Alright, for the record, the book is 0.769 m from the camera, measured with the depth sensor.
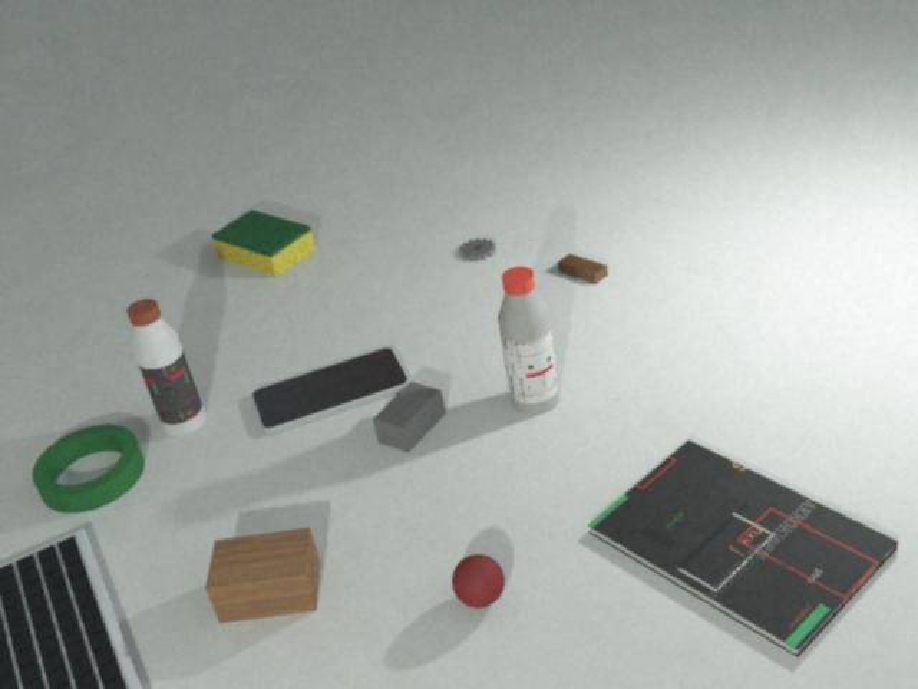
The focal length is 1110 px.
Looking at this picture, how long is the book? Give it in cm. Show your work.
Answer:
Depth = 76.9 cm (as stated)
Endpoints: (644, 478), (850, 601)
Size in the image = sqrt((850 - 644)**2 + (601 - 478)**2) = 240 px
Real size = depth * size in the image / focal length = 76.9 * 240 / 1110 = 16.6 cm
